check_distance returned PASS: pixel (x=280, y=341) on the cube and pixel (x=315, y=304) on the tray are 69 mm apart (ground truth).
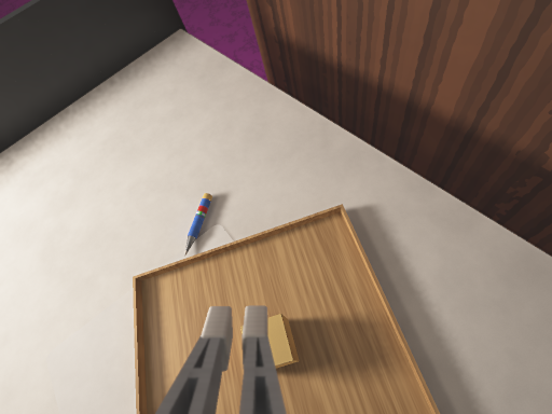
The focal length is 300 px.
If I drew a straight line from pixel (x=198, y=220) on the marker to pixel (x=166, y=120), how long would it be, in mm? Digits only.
244
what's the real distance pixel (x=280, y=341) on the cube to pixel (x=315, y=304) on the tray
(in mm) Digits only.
69
